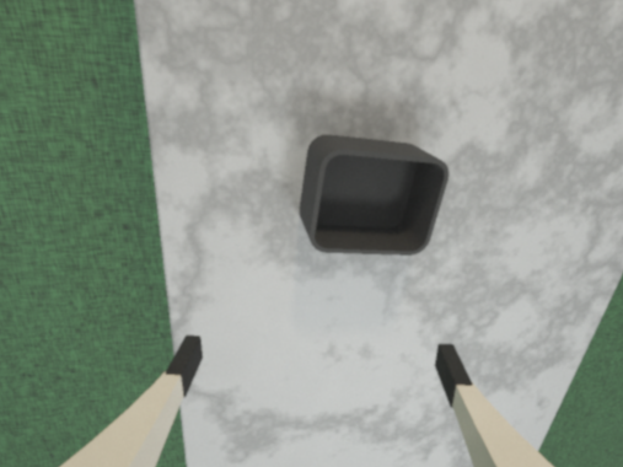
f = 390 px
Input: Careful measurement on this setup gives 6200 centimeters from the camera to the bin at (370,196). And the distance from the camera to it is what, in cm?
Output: That 6200 centimeters doesn't fit this picture. I'd estimate 36.3 centimeters.
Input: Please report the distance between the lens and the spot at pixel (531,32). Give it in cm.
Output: 32.9 centimeters
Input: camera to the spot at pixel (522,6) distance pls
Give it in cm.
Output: 31.8 centimeters
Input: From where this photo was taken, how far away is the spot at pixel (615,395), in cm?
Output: 187.6 centimeters
